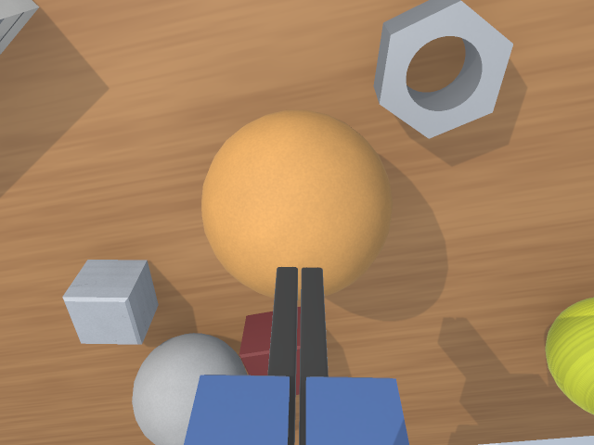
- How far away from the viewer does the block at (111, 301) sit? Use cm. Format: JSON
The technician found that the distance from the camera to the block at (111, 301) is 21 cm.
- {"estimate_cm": 21}
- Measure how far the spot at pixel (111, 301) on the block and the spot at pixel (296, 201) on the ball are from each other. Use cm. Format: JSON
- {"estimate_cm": 11.8}
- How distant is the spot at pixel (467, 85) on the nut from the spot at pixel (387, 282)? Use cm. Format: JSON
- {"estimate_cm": 10.7}
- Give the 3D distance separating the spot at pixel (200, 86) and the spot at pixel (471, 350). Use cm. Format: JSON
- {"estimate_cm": 20.2}
